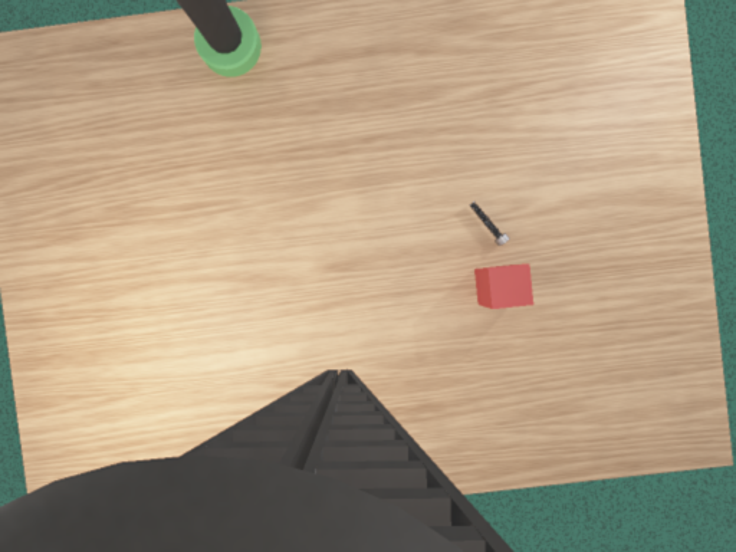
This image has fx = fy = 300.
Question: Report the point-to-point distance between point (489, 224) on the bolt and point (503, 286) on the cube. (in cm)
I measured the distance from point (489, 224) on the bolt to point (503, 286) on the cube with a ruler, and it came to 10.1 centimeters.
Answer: 10.1 cm.

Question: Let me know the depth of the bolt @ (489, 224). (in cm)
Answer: ~45.8 cm.

